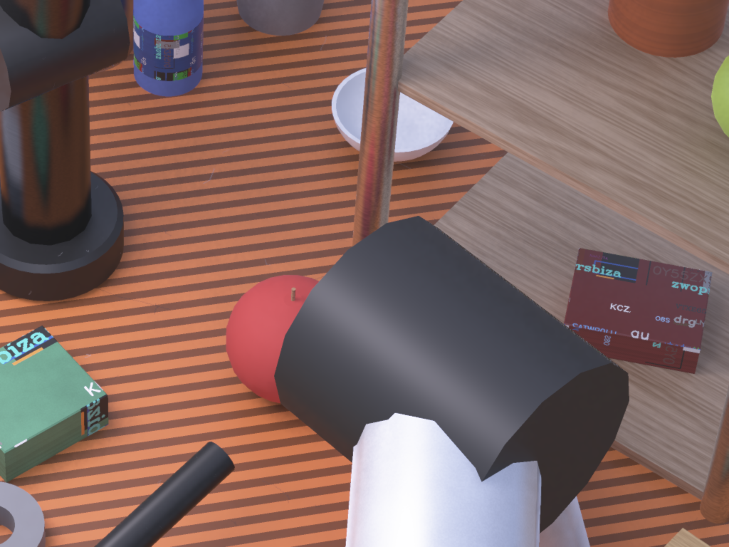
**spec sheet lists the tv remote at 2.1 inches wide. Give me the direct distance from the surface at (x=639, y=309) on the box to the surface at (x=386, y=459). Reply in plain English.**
Estimated: 27.7 inches.

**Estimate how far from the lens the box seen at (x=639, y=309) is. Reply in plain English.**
Approximately 72.4 inches.

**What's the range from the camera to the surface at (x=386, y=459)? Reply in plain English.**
That's 45.5 inches.

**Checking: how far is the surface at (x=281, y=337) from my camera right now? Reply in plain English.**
About 69.3 inches.

